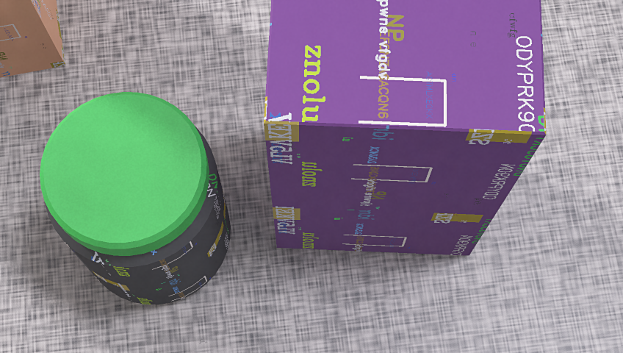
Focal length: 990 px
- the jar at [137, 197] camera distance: 15.6 inches
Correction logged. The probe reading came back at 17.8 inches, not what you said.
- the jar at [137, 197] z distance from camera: 17.8 inches
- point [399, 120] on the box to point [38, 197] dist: 10.8 inches
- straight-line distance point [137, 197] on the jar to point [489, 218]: 6.9 inches
